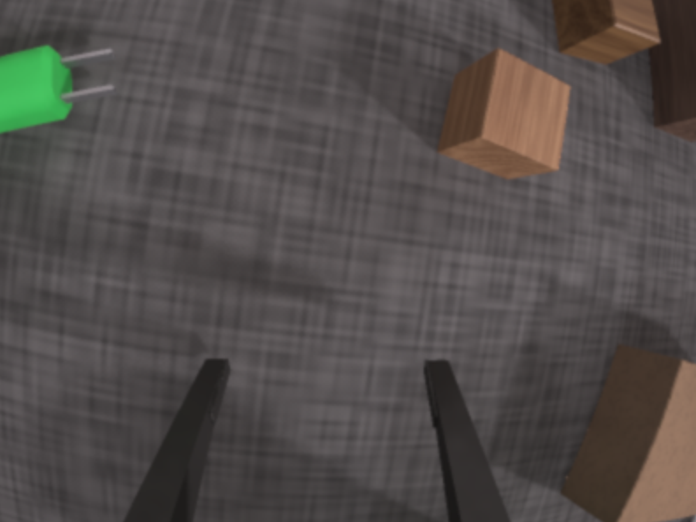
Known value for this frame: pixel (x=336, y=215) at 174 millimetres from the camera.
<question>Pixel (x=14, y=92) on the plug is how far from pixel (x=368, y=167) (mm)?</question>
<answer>134 millimetres.</answer>
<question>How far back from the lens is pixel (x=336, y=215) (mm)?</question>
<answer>174 millimetres.</answer>
